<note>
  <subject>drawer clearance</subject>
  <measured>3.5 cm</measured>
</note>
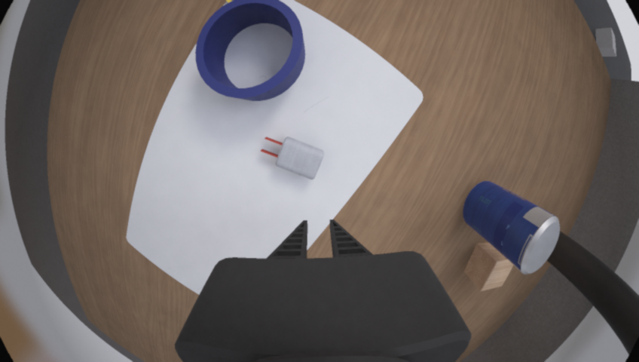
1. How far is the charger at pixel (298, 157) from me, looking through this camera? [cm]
Close to 20.1 cm.
